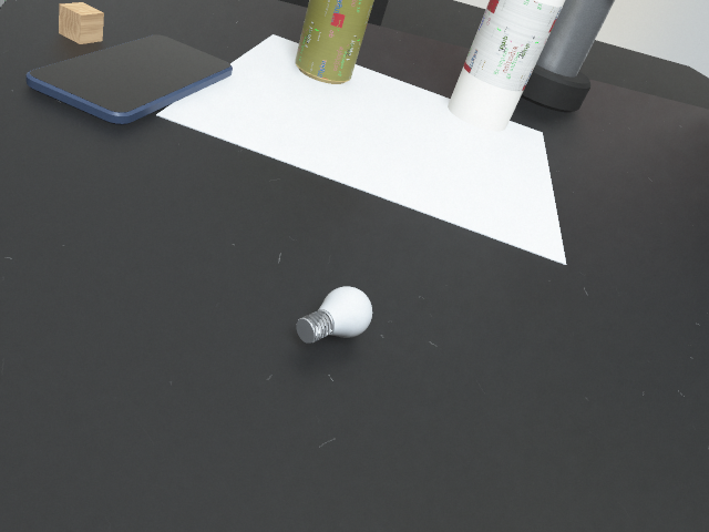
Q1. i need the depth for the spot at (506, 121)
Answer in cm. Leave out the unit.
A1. 57.4

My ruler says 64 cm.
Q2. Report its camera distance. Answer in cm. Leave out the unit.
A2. 64

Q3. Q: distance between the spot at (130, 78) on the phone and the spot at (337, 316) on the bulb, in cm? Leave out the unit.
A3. 28.6

